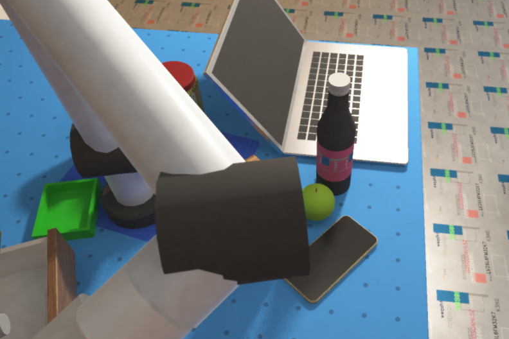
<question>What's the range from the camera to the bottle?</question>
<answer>about 719 mm</answer>
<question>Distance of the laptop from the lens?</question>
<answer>about 993 mm</answer>
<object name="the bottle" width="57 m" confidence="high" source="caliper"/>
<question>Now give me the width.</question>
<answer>57 m can't be right. It looks like about 57 mm.</answer>
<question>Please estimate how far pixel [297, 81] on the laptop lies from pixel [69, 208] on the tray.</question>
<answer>about 490 mm</answer>
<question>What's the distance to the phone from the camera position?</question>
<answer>about 745 mm</answer>
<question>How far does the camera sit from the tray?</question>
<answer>about 811 mm</answer>
